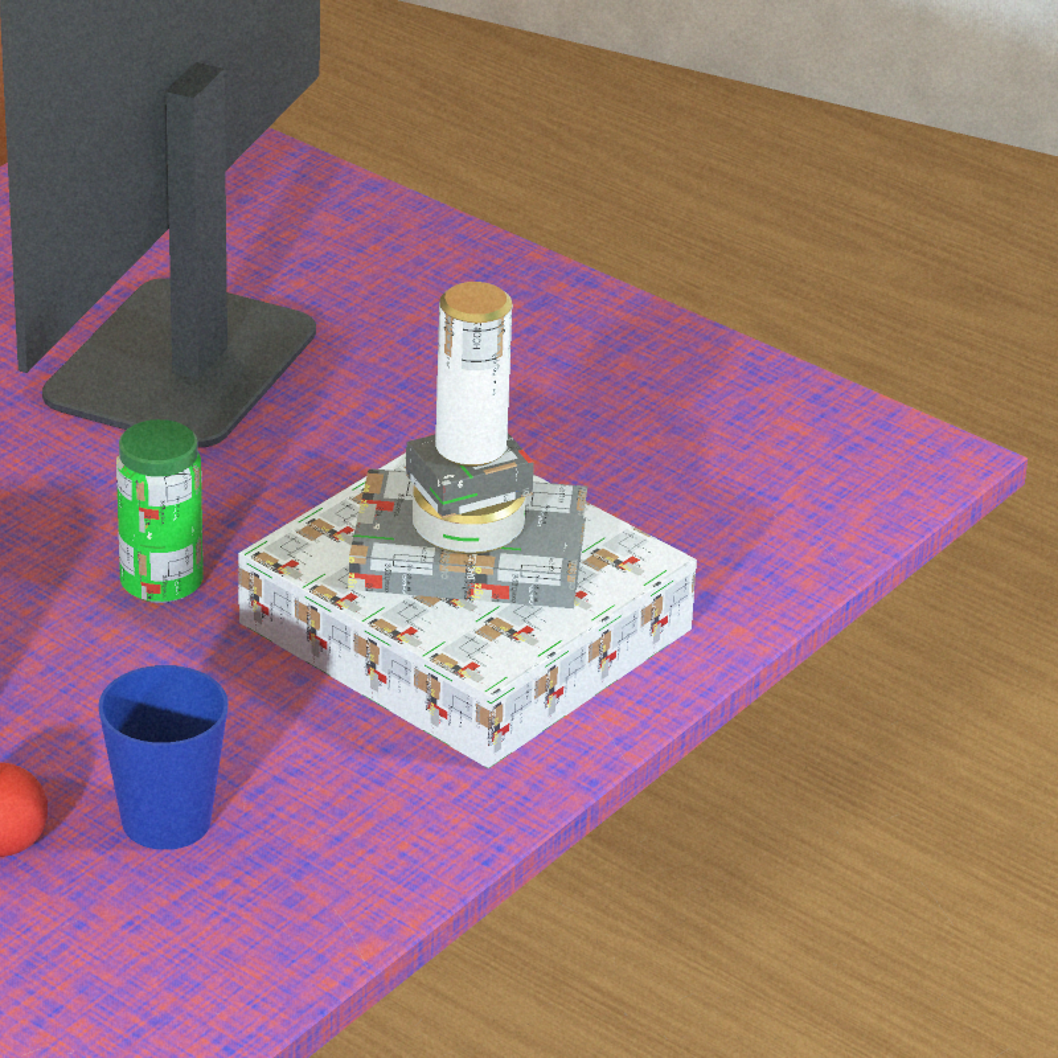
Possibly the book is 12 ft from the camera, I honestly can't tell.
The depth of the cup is 8.6 ft.
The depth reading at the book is 9.3 ft.
